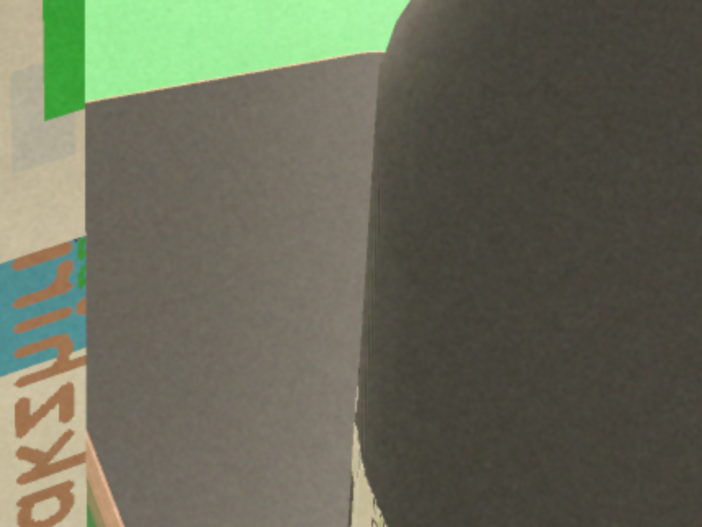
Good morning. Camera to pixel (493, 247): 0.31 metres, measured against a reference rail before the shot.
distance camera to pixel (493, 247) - 0.31 metres
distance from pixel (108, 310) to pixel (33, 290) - 0.16 metres
